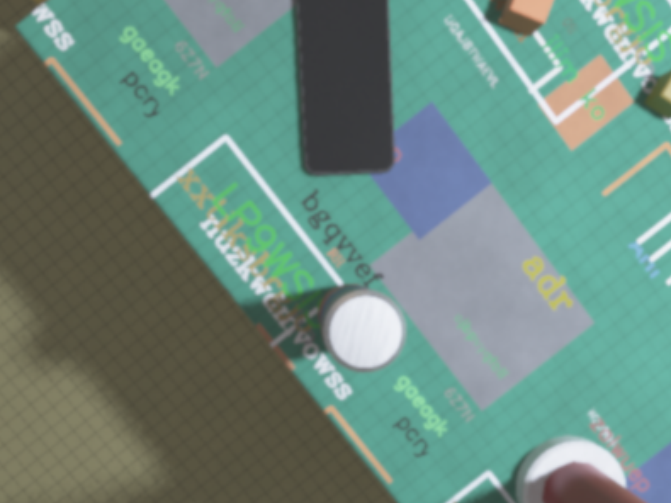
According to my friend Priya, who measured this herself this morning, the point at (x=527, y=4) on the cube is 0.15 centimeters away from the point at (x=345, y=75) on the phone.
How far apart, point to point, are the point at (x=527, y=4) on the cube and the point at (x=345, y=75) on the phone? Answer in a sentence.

That 0.15 centimeters doesn't fit this picture. I'd estimate 15.1 centimeters.

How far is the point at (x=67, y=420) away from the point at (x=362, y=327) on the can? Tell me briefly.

About 102 centimeters apart.

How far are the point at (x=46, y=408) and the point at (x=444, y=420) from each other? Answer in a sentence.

That's roughly 96 centimeters.

